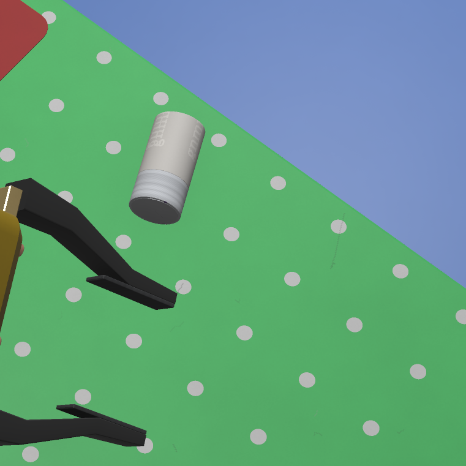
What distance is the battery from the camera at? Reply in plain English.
It's 966 mm away.
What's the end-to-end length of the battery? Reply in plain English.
Maybe 55 mm.
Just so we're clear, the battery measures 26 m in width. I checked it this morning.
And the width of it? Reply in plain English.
It looks closer to 26 mm, so I'd double-check that 26 m.
